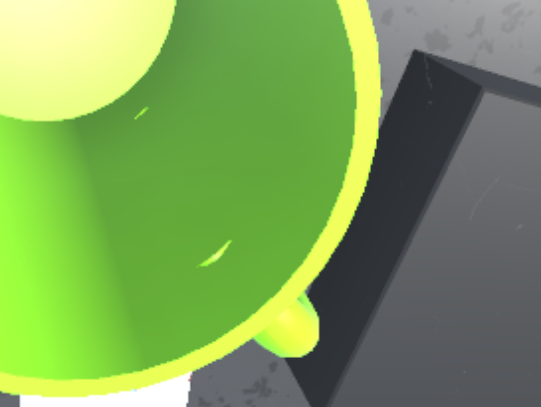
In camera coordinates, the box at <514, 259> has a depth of 21.1 cm.
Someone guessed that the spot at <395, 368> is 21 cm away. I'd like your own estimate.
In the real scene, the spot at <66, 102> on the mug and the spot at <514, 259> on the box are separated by 12.4 cm, point to point.
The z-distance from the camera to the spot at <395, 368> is 21.6 cm.
